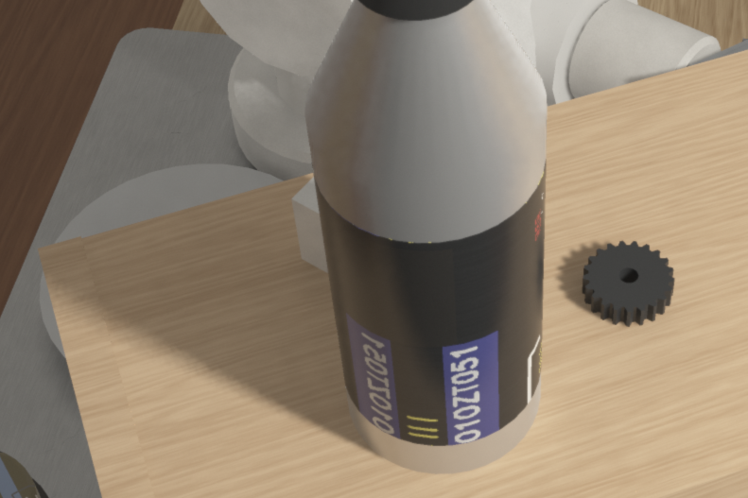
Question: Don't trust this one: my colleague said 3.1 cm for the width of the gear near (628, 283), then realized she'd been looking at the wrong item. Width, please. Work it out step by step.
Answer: Depth ≈ 47.6 cm
Edges: (582, 283), (673, 283)
Size in the image = 673 − 582 = 91 px
Focal length ≈ 1560 px
Physical size = depth × size in the image ÷ focal length = 47.6 × 91 ÷ 1560 = 2.8 cm
